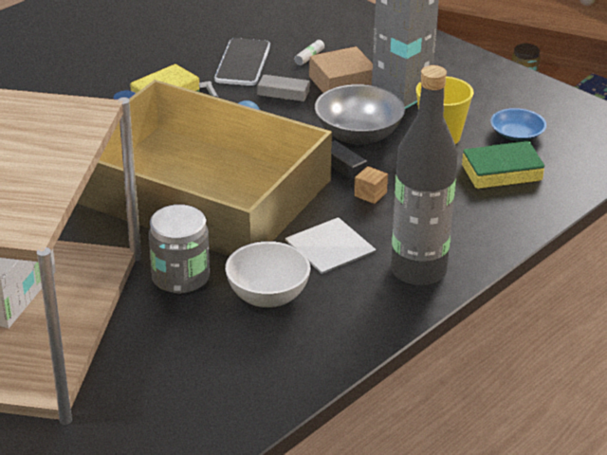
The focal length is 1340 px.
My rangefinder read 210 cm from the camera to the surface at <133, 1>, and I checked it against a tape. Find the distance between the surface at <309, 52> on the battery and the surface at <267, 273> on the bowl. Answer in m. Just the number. 0.52
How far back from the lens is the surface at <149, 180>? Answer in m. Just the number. 1.57
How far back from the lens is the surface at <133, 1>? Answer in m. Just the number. 2.1
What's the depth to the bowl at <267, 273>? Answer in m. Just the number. 1.53
